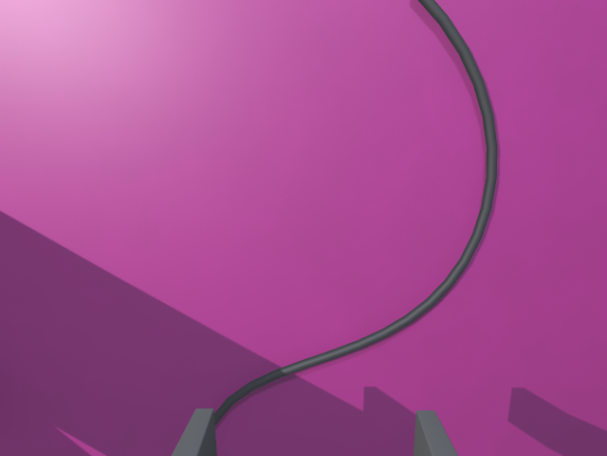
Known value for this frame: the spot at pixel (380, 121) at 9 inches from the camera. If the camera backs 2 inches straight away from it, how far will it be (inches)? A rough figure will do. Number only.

11

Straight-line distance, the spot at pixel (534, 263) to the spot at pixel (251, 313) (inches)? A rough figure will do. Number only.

7

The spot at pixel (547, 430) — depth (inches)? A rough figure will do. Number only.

11

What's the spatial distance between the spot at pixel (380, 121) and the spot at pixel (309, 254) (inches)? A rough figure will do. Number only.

3

